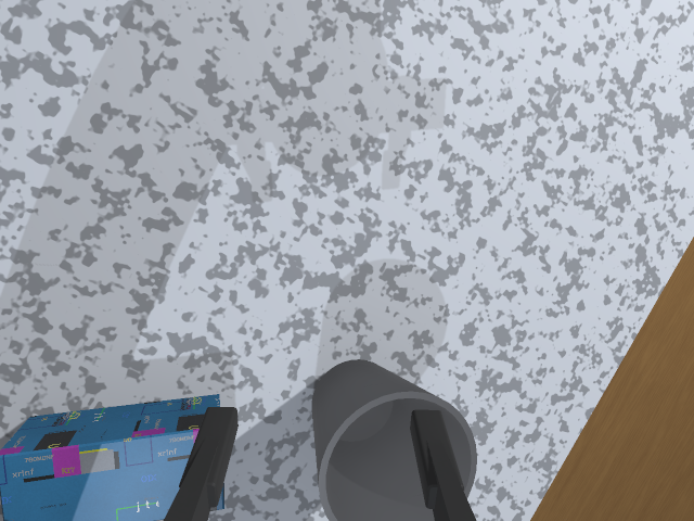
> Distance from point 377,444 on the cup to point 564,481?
~1253 mm.
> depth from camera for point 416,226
~286 mm.
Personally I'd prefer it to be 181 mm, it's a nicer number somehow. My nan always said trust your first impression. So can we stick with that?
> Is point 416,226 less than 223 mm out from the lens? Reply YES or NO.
NO.
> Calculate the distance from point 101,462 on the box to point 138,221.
~114 mm.
